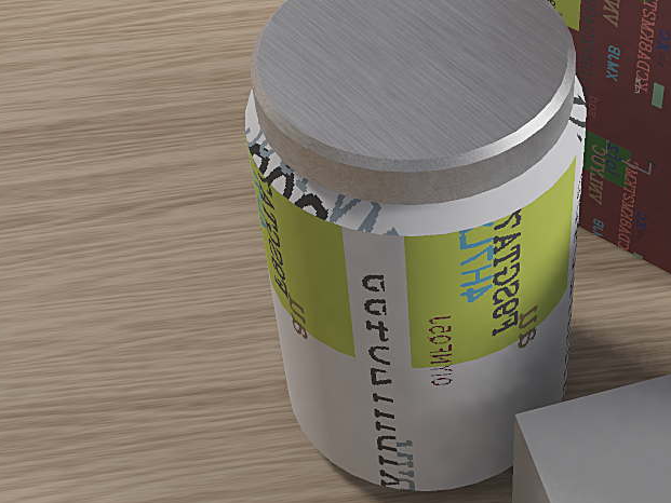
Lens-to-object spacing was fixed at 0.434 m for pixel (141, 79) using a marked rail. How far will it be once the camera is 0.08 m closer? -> That would be 0.354 m.
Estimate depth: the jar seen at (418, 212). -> It's 0.26 m away.
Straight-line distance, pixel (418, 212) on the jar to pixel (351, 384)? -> 0.056 m
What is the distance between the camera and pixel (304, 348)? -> That's 0.306 m.
